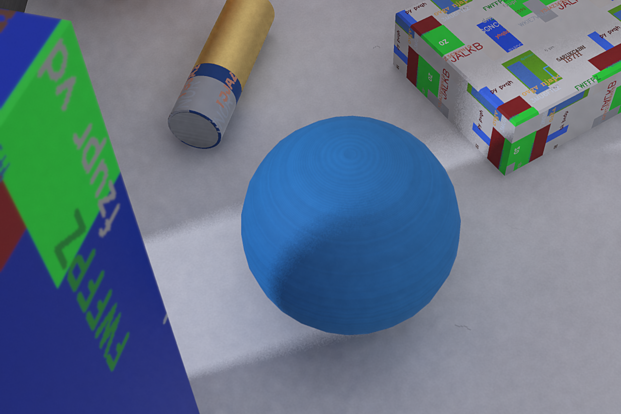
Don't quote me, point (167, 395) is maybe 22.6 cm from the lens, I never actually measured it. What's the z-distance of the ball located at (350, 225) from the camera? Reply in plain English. Roughly 23.7 cm from the viewpoint.
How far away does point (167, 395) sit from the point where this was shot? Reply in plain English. 19.5 cm or so.
